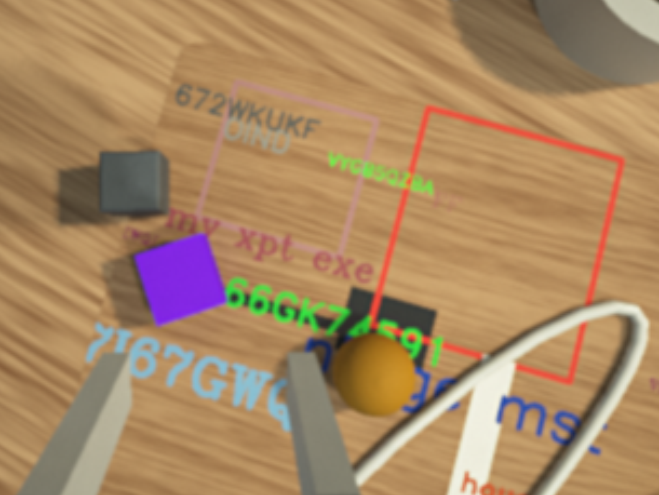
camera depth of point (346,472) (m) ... 0.1
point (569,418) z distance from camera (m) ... 0.32
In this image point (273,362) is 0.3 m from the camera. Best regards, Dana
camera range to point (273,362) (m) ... 0.3
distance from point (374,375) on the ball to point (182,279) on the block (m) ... 0.1
